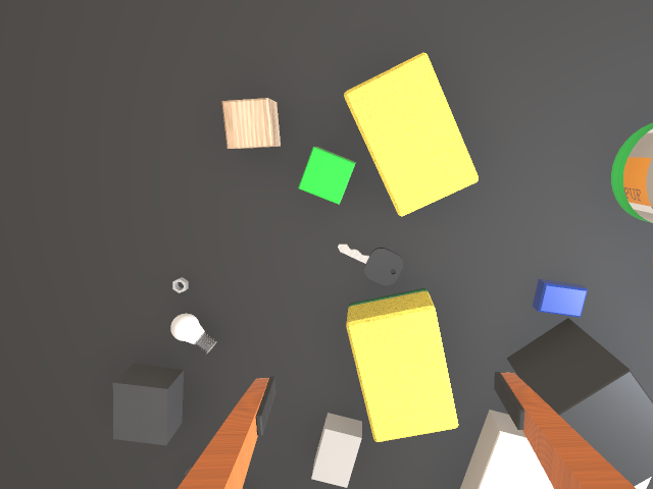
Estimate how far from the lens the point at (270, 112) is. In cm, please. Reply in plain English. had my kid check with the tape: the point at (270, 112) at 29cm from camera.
The camera is 29cm from the point at (270, 112).

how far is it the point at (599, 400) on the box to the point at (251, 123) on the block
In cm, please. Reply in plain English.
Straight line: 26.7cm.

